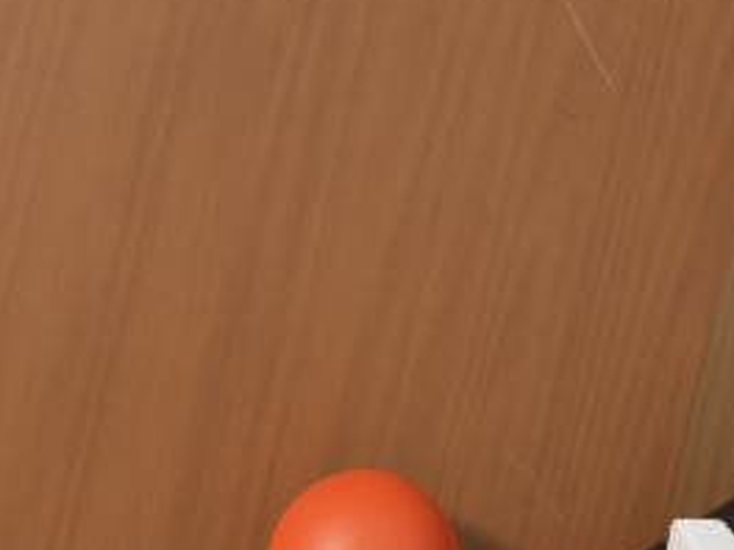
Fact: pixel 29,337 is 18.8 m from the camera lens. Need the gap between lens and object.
18.8 m can't be right. It looks like about 18.8 cm.
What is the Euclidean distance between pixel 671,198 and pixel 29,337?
Looks like 16.5 cm.
